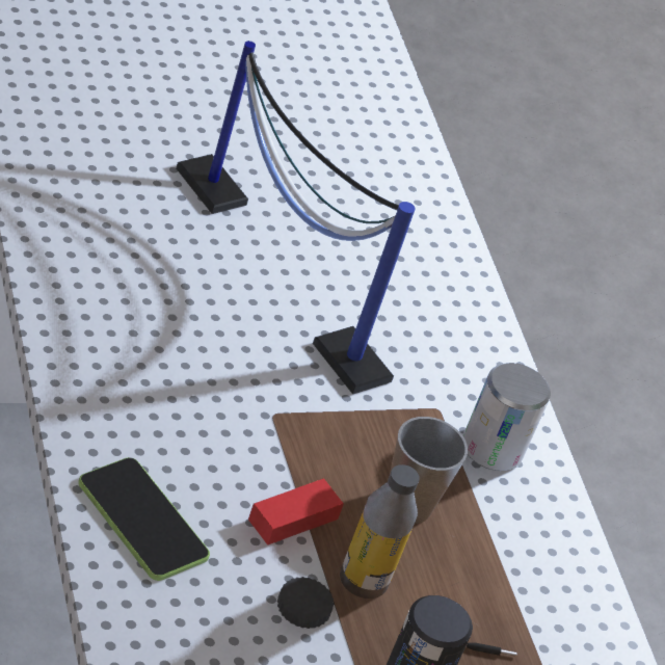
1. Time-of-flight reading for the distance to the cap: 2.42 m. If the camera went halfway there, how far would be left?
1.21 m
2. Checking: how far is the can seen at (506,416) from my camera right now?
About 2.57 m
